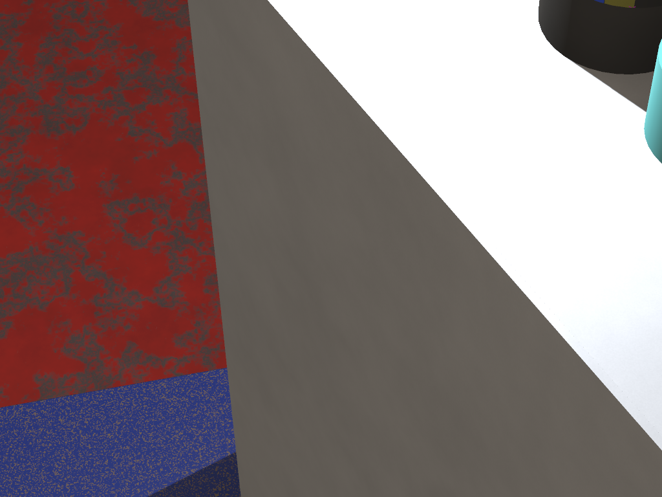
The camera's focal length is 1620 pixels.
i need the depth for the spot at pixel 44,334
220.6 centimeters
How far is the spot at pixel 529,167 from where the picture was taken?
70.2 centimeters
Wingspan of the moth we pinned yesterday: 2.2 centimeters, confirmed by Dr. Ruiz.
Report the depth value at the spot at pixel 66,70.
254 centimeters
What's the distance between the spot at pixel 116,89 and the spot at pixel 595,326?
193.7 centimeters
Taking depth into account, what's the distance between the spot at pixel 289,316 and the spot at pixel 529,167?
28.9 centimeters
